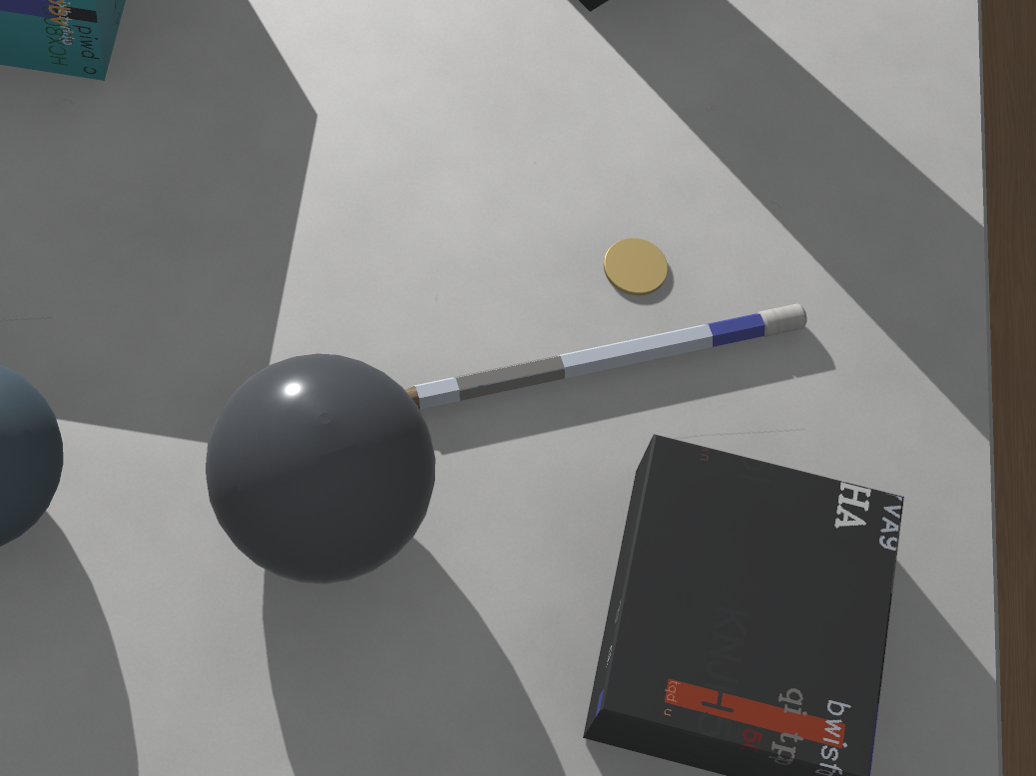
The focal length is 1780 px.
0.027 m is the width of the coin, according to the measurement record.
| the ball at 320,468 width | 0.083 m |
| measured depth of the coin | 0.758 m |
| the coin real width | 0.027 m |
